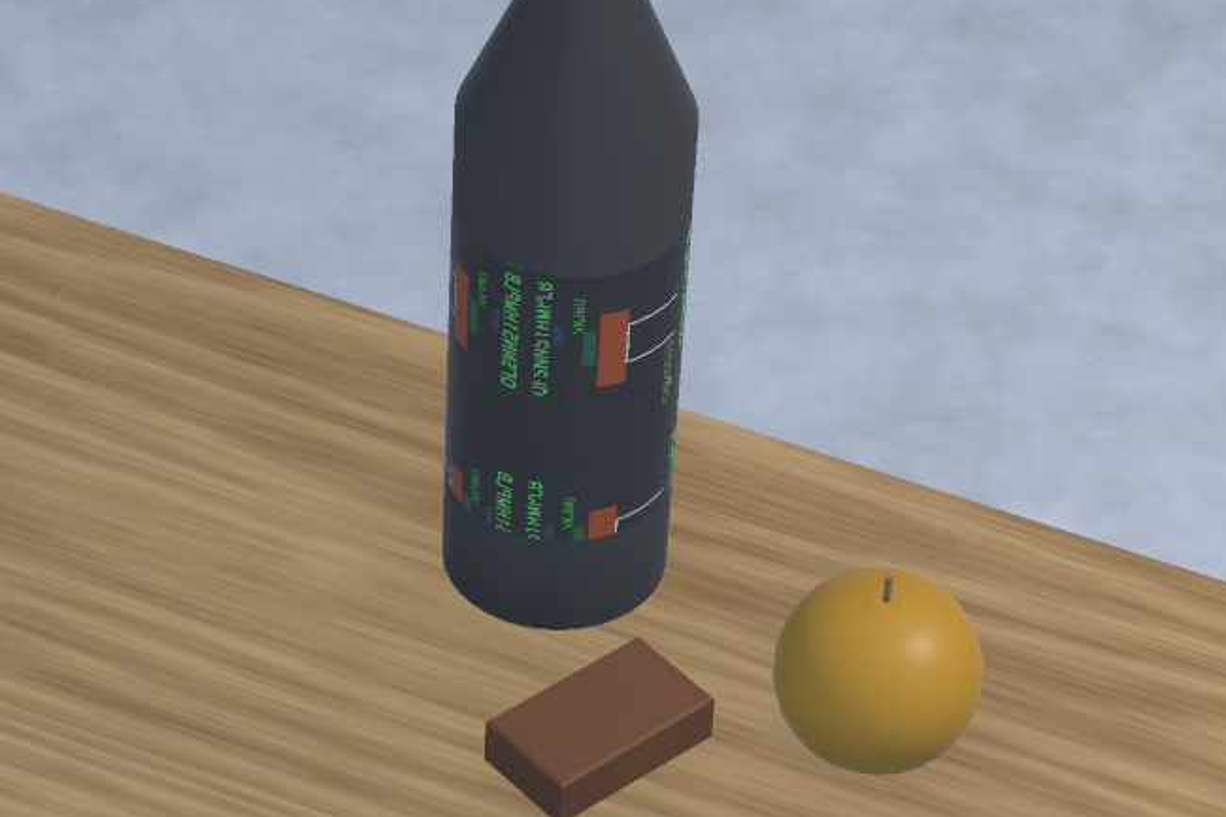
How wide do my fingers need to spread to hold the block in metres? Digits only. 0.04
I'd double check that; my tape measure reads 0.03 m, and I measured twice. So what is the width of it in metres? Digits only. 0.03
